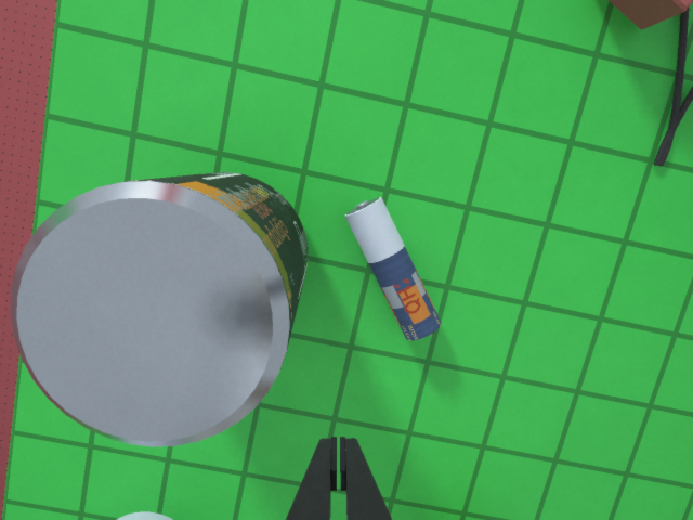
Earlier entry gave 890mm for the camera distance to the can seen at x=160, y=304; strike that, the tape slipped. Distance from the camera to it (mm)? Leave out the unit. 134
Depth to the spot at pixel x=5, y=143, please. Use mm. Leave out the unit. 1013
